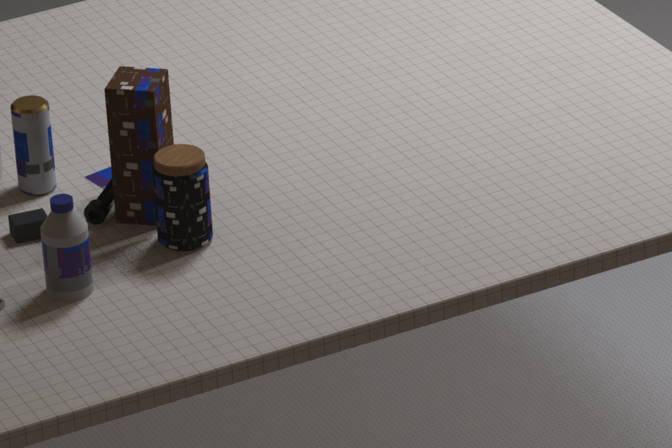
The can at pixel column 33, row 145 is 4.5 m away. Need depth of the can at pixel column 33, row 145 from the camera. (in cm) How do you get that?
Distance ≈ 450.0 cm (from the question)
No estimate is needed, so the answer is 450.0 cm.
